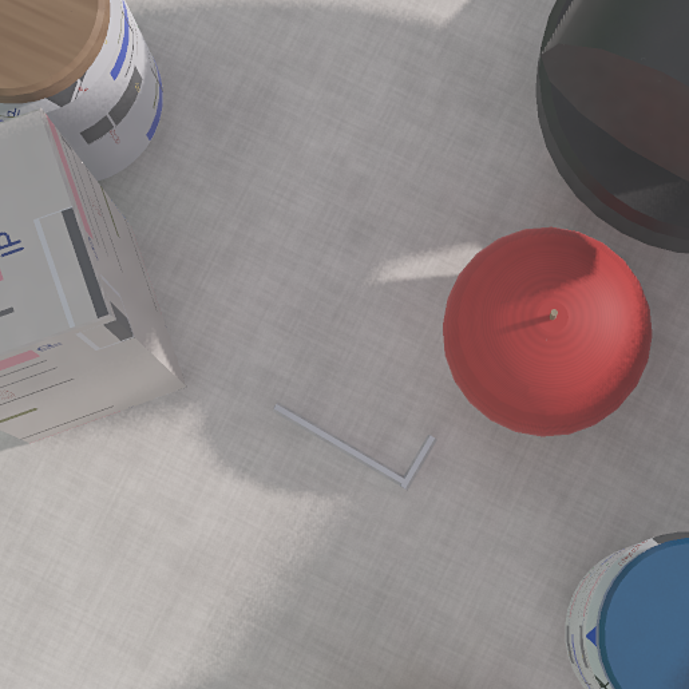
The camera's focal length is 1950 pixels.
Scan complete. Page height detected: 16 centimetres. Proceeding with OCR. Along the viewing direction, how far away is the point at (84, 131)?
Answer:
roughly 74.3 centimetres
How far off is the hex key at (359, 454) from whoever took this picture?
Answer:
roughly 79.4 centimetres
